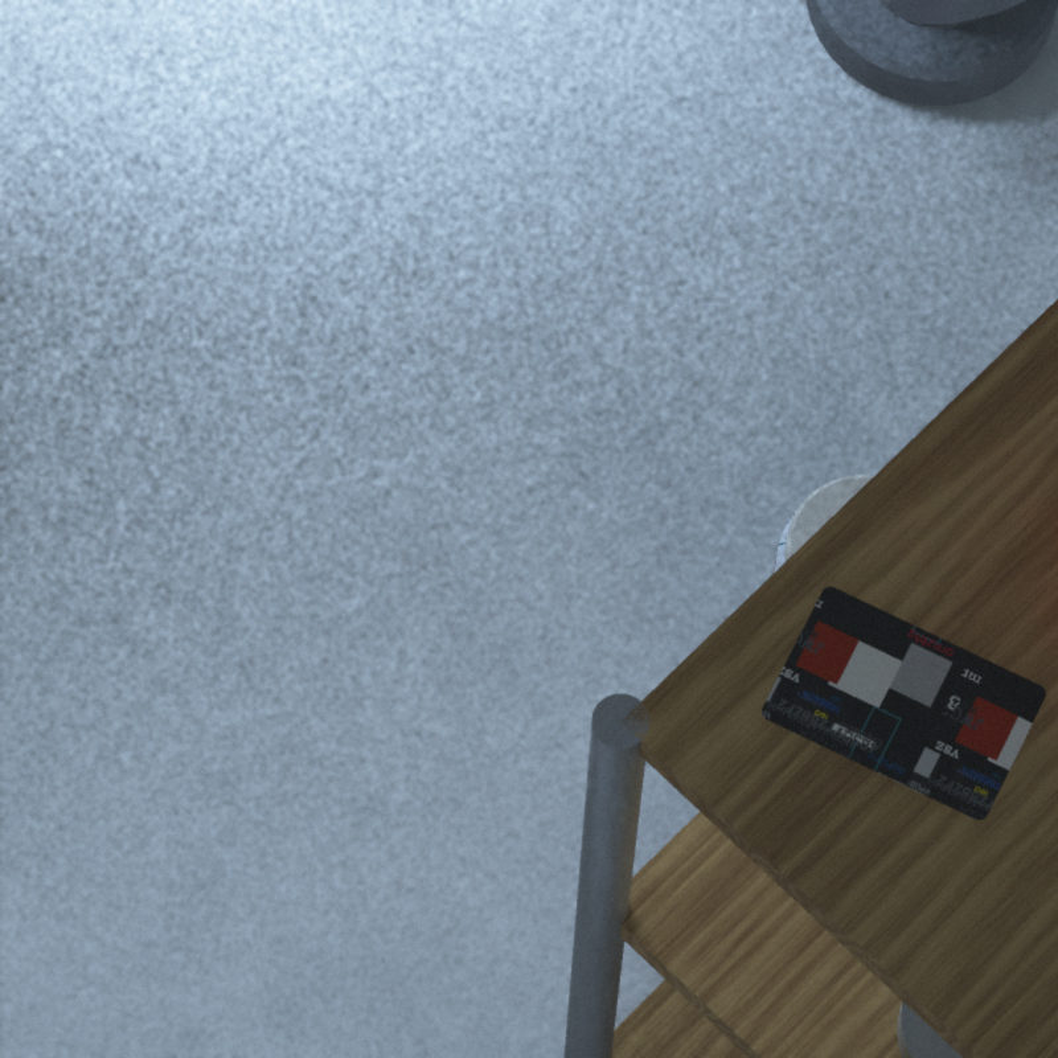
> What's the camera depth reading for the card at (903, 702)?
Roughly 5.8 feet
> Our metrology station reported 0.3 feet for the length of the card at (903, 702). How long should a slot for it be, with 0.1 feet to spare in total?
0.4 feet
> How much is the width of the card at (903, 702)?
Roughly 0.2 feet
